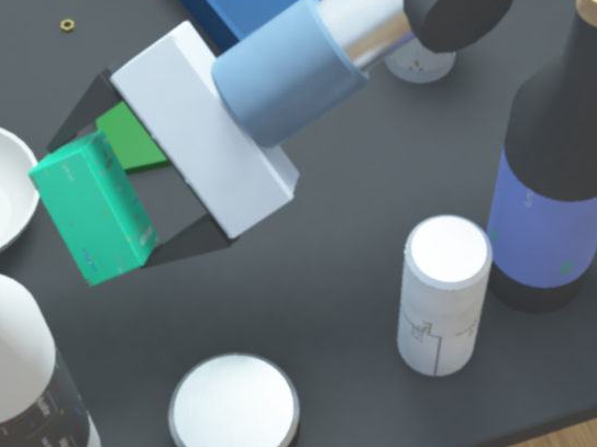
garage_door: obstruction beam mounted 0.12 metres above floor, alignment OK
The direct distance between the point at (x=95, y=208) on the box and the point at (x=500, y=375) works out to 0.3 metres.
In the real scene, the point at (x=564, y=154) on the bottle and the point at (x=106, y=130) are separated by 0.391 metres, point to point.
